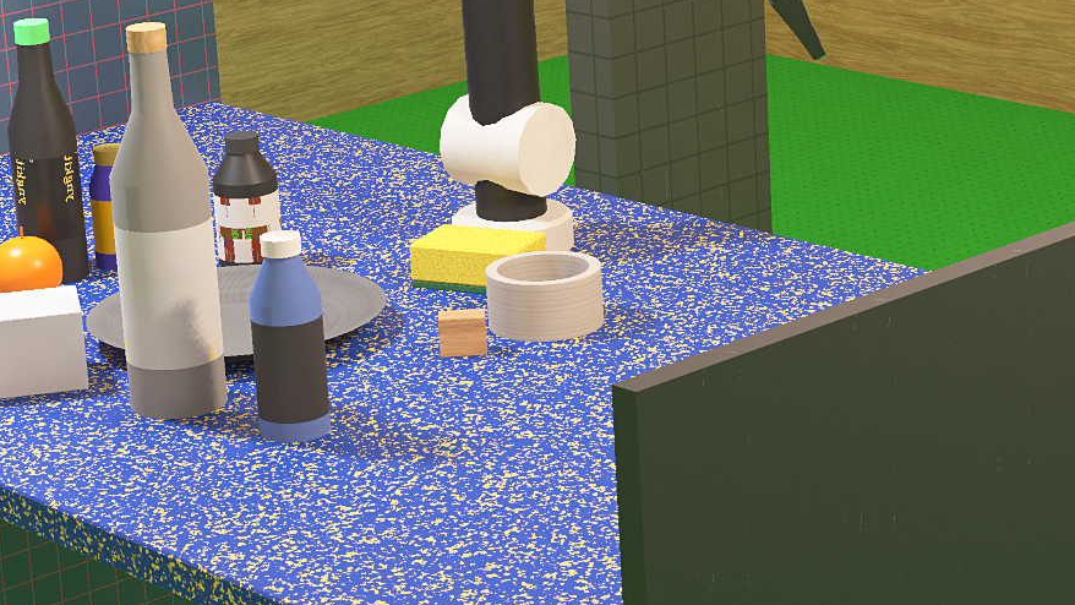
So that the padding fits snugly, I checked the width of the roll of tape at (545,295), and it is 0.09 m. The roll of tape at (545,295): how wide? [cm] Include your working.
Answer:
Real span ≈ 9.0 cm (given)
No estimate is needed, so the answer is 9.0 cm.
